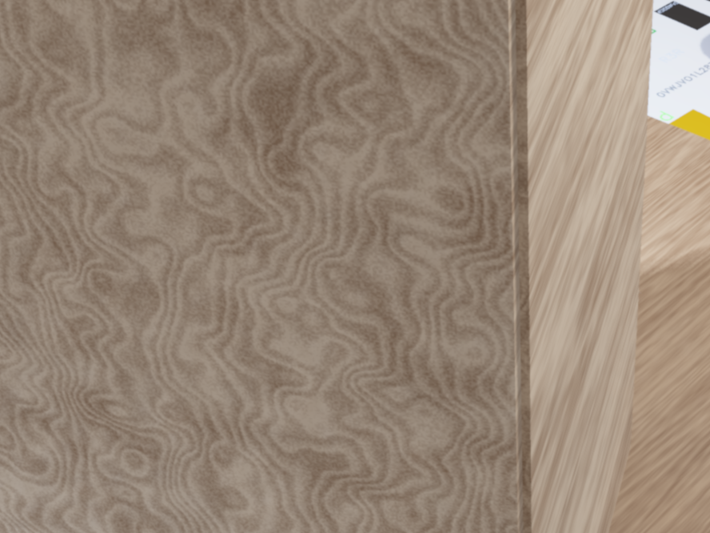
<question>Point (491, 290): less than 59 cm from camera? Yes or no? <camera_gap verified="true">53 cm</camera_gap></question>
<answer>yes</answer>
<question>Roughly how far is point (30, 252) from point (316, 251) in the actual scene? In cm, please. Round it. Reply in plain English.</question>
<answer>I get 13 cm.</answer>
